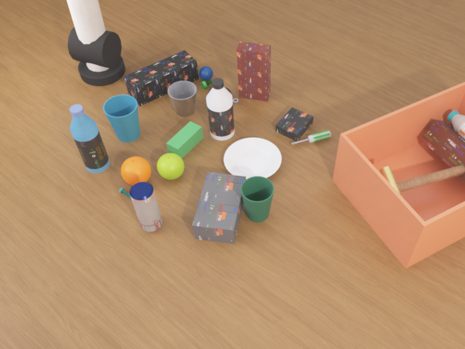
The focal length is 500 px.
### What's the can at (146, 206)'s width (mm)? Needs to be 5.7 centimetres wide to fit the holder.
50

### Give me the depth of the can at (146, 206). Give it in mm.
1131

